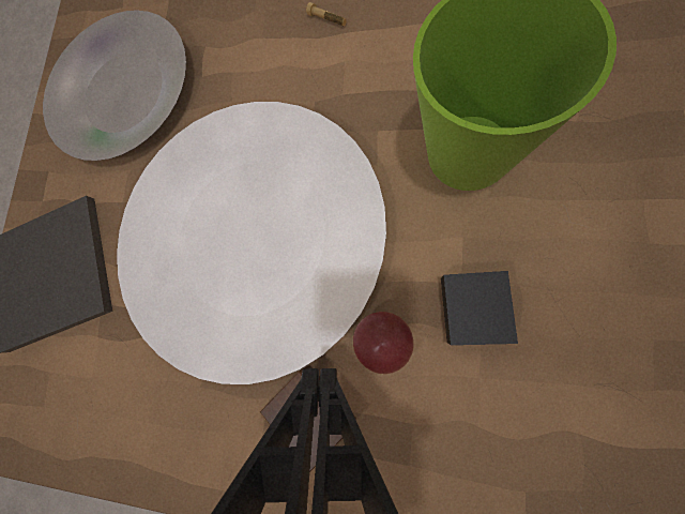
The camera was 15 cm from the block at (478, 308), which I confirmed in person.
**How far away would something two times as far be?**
It works out to 30 cm.

